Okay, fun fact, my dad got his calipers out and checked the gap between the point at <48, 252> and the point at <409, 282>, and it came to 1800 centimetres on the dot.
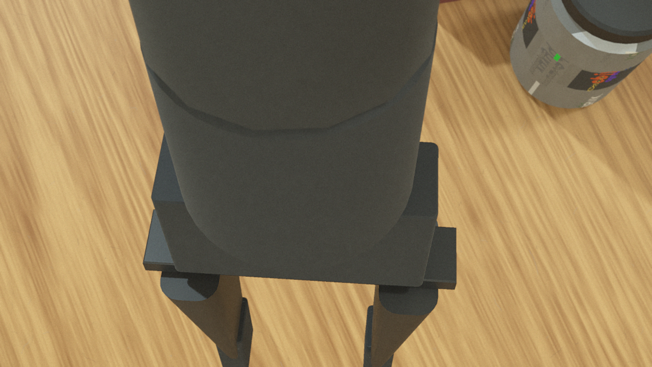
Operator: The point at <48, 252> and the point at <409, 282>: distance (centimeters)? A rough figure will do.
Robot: Roughly 35 centimetres. The 1800 centimetres figure must have the wrong number or unit.
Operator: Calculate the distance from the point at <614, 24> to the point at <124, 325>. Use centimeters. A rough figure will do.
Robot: 33 centimetres.
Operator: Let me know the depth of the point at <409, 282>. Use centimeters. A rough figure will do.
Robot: 26 centimetres.
